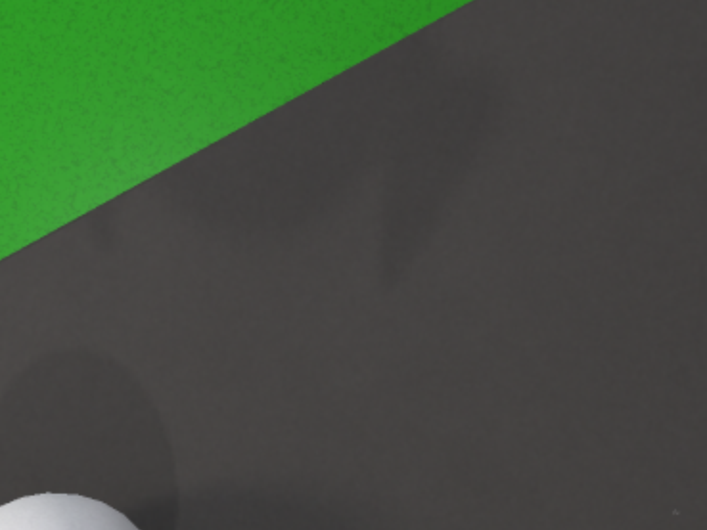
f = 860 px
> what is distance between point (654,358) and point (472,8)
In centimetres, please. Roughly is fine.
12 cm.
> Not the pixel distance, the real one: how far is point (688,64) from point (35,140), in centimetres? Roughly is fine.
104 cm.
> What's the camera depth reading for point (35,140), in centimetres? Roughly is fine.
116 cm.
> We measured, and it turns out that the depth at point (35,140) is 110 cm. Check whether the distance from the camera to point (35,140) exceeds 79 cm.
Yes.
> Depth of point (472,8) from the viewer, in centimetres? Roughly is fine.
26 cm.
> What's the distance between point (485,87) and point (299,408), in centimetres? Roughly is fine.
11 cm.
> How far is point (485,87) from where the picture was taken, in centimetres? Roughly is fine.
25 cm.
